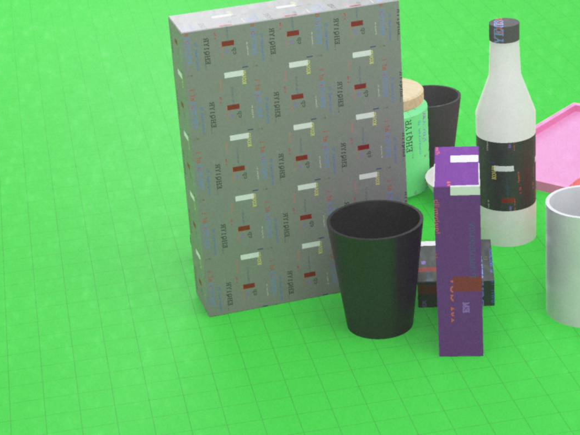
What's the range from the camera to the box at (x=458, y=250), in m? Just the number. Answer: 1.42
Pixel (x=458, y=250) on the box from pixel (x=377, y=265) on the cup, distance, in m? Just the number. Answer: 0.08
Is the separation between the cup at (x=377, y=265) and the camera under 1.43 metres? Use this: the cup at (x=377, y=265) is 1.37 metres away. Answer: Yep.
